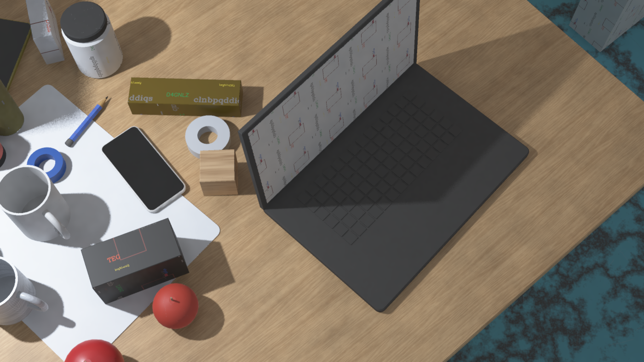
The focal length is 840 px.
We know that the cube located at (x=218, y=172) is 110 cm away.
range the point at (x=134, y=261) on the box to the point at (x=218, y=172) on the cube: 16.3 cm
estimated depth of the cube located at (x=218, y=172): 110 cm
